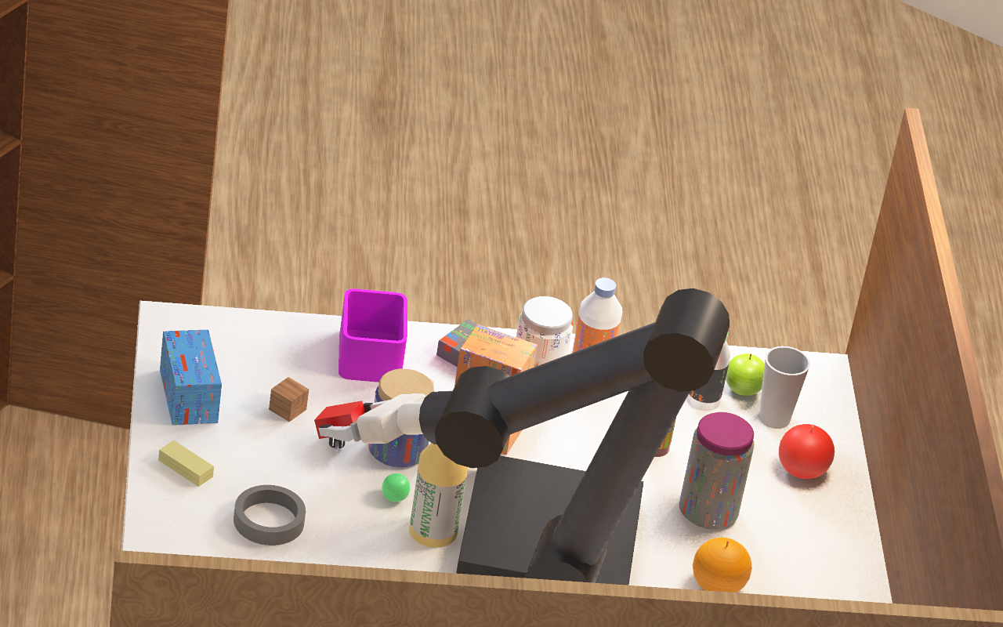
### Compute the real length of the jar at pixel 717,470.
0.17 metres

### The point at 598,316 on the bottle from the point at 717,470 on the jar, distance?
0.36 metres

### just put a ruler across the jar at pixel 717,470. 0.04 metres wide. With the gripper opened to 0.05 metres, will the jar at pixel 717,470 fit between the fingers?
Yes

